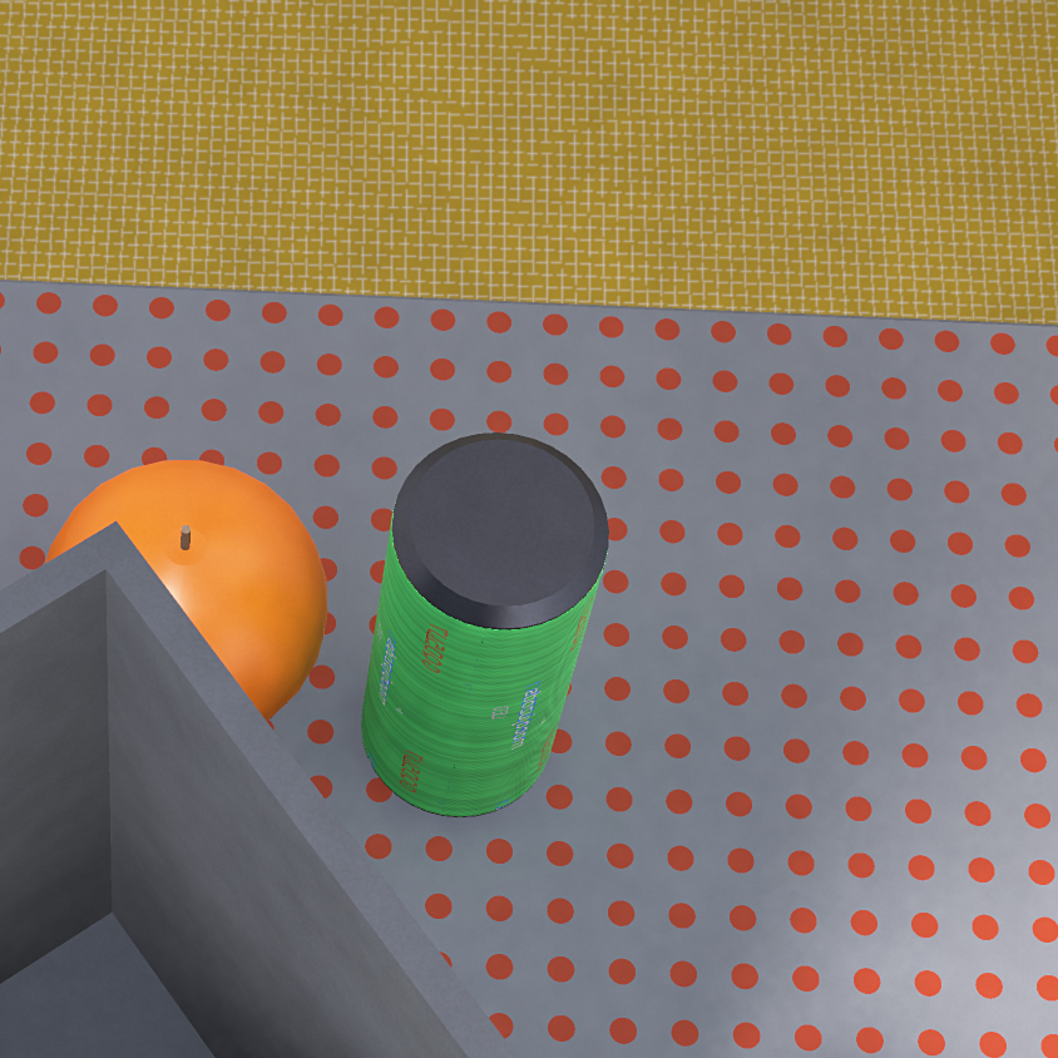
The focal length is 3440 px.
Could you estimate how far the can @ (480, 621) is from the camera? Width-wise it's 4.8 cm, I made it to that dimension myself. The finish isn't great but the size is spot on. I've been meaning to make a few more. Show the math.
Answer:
True size ~ 4.8 cm (your figure)
Edge pixels: (379, 600), (579, 650)
Size in pixels = sqrt((579 - 379)**2 + (650 - 600)**2) = 206 px
Distance = focal length * true size / size in pixels = 3440 * 4.8 / 206 = 80.2 cm
